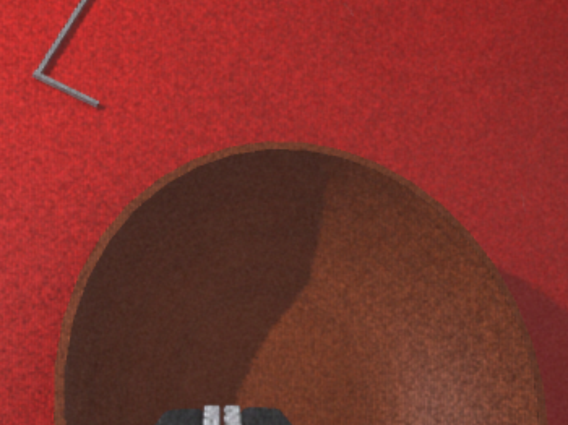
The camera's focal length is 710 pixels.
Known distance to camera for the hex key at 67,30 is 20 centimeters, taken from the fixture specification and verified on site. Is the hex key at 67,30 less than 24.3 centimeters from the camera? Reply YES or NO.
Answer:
YES
